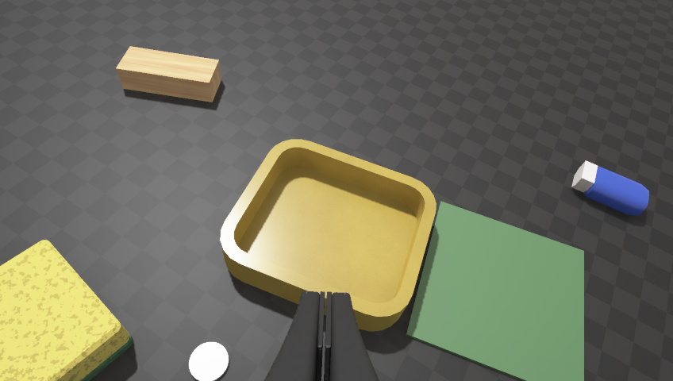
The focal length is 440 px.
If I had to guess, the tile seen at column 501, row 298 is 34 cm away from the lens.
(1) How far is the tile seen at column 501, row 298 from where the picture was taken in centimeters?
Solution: Around 27.1 cm.
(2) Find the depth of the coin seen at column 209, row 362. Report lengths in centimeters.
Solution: Around 23 cm.
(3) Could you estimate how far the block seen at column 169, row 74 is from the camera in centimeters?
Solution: Around 33.2 cm.
